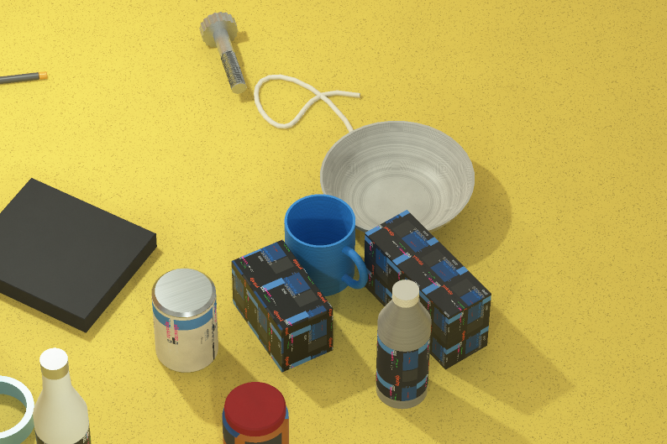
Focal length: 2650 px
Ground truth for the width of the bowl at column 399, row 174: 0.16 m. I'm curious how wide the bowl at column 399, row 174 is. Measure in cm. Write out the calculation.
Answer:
Actual size = 16.0 cm (your figure)
So the width is 16.0 cm.
